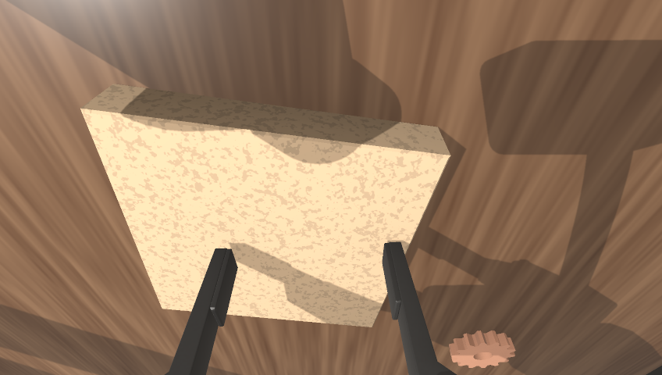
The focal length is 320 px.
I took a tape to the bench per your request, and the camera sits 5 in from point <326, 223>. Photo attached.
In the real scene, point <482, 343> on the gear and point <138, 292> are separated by 9 in, point to point.
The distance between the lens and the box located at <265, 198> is 4.7 in.
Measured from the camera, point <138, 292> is 7.9 in away.
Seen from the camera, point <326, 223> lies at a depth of 5 in.
